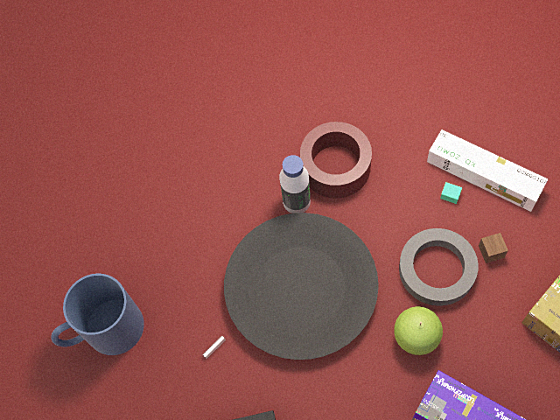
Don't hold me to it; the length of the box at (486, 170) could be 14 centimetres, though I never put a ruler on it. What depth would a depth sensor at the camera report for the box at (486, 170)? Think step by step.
Real span ≈ 17.7 cm
Endpoints: (432, 145), (539, 195)
Span in pixels = √((539 - 432)² + (195 - 145)²) = 118 px
Focal length ≈ 820 px
Distance = focal length · real span / span in pixels = 820 · 17.7 / 118 = 123.0 cm
